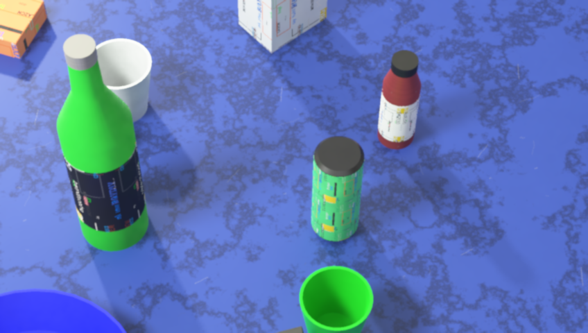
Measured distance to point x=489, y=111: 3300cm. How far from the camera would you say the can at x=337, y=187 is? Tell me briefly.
Its depth is about 127.7cm.
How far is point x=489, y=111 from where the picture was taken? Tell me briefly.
I think there's been a mix-up: it looks like 147.9cm, not 3300cm.
